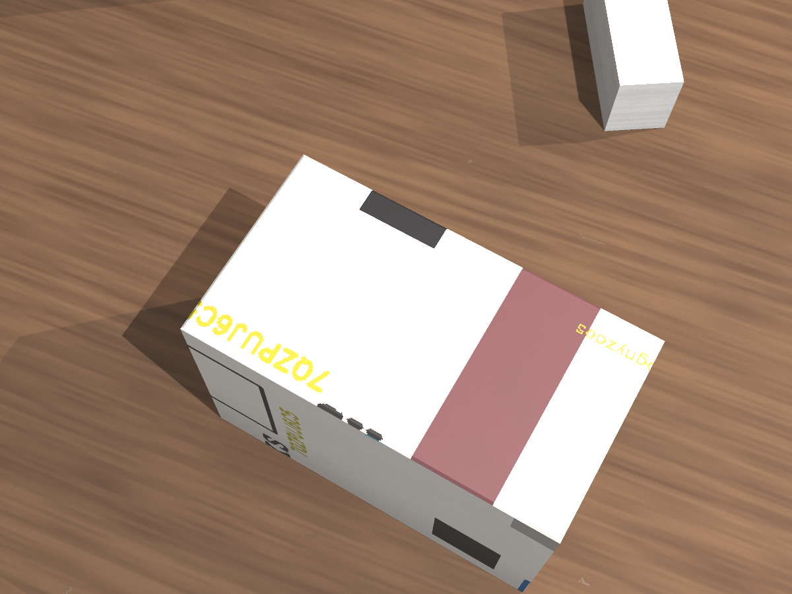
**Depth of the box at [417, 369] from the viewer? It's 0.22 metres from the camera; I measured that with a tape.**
0.22 metres

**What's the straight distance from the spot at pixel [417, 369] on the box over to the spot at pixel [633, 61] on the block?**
about 0.12 metres

